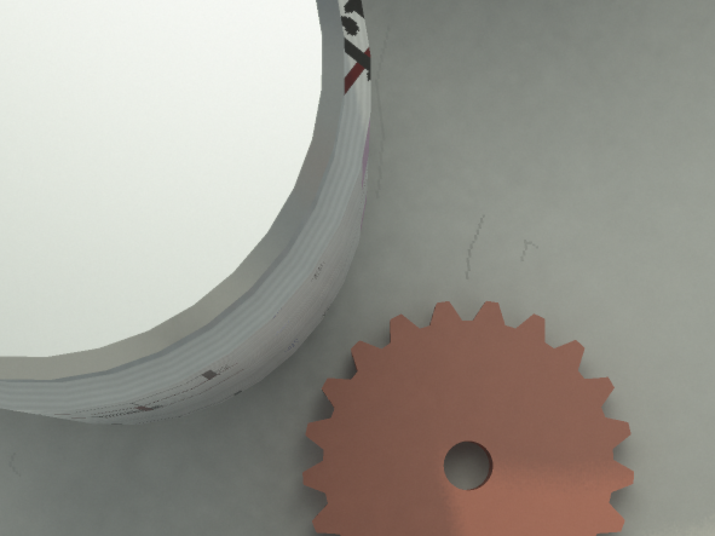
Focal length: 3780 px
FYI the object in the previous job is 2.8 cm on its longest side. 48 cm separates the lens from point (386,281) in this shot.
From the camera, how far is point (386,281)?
48 cm
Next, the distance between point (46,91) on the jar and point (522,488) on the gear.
about 14.3 cm
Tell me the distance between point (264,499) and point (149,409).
about 7.5 cm
